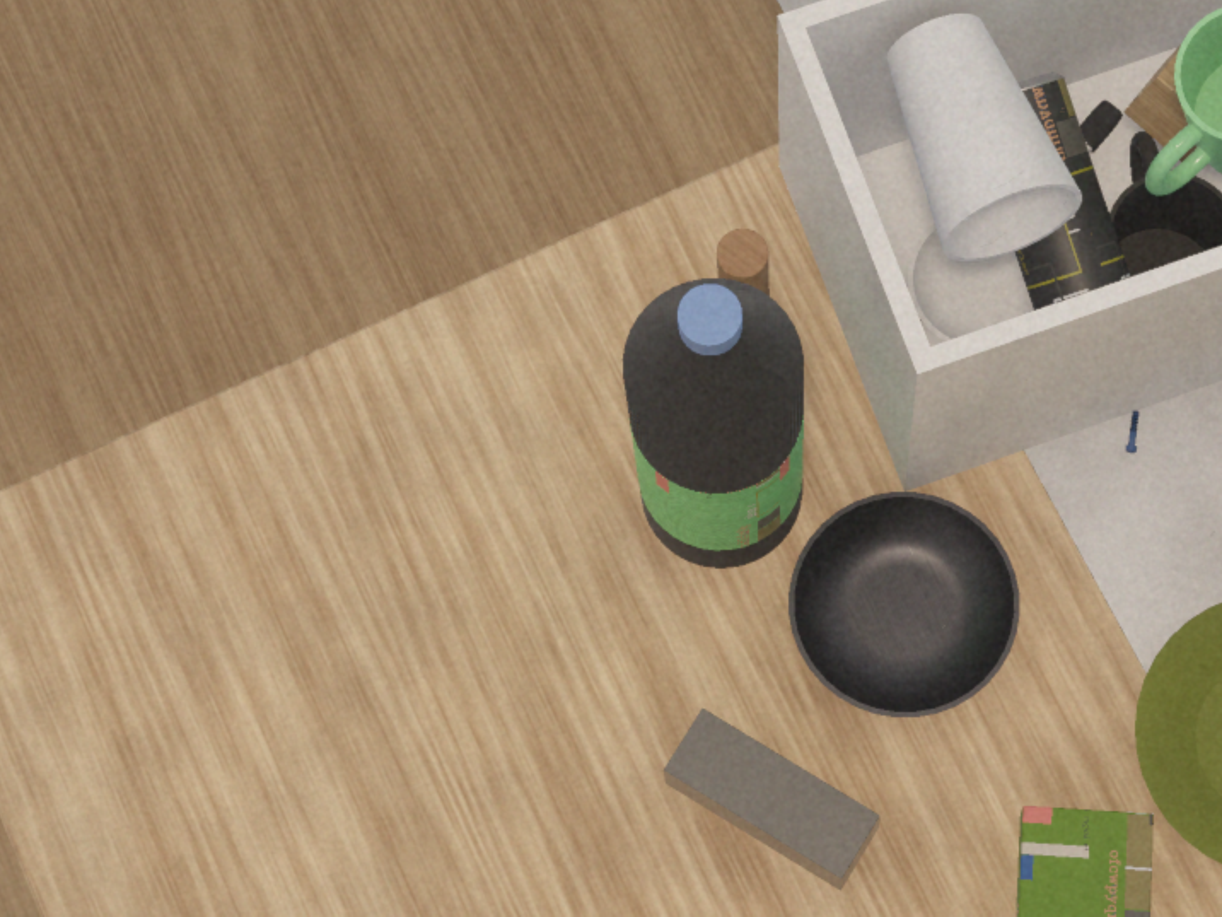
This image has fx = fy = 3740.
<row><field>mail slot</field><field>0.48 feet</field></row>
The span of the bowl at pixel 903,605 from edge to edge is 0.4 feet.
